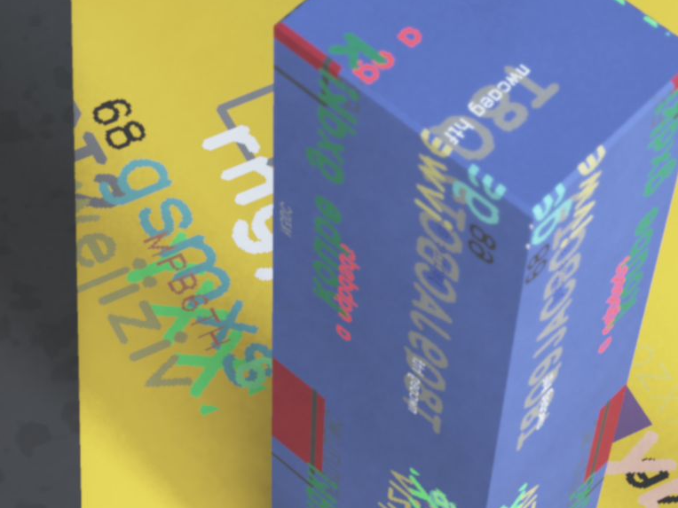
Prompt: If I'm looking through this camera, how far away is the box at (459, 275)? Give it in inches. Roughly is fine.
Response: 14

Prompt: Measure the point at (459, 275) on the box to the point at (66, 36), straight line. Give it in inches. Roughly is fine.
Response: 10

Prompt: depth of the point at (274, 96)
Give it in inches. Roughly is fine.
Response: 14

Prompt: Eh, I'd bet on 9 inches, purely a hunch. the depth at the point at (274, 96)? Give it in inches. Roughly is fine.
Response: 14

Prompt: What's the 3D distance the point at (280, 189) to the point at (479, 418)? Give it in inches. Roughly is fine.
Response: 2

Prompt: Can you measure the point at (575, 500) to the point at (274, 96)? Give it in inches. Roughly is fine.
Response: 5

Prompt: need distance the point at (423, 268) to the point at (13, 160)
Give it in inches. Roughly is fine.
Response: 9

